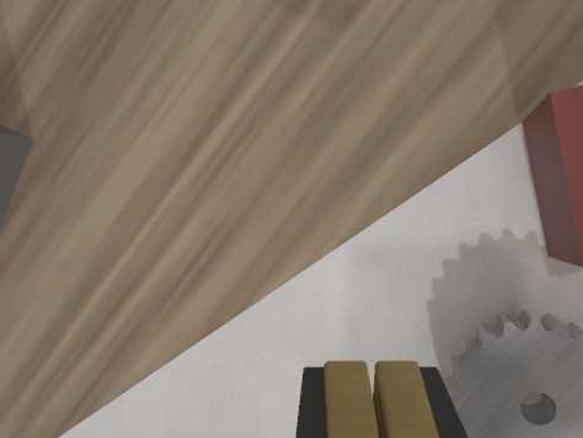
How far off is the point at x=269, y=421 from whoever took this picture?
6.2 inches.

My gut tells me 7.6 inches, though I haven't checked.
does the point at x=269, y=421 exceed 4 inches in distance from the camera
Yep.

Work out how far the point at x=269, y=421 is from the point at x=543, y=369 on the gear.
2.9 inches.

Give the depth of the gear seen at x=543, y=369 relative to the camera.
5 inches.

